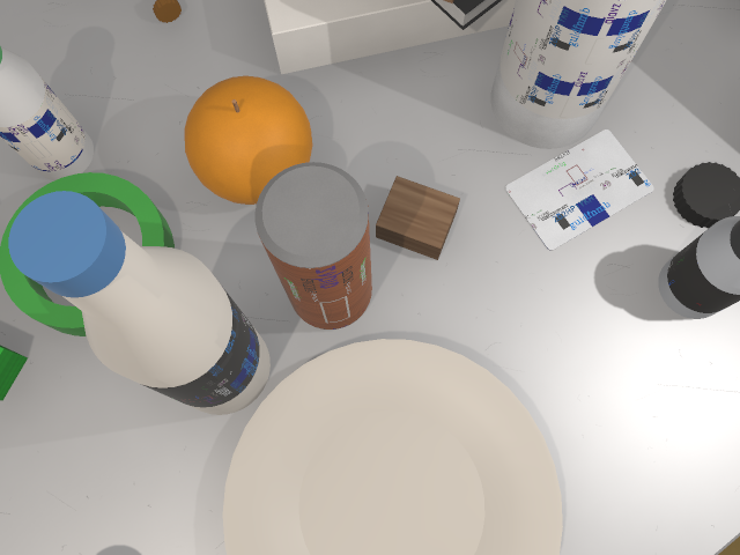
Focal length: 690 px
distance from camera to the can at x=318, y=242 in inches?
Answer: The can at x=318, y=242 sits about 12.3 inches away.
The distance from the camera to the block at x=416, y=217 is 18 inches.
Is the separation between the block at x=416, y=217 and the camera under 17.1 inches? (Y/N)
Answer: N
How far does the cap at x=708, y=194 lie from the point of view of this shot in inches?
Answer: That's 18.4 inches.
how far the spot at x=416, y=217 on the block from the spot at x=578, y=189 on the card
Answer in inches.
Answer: I get 4.8 inches.
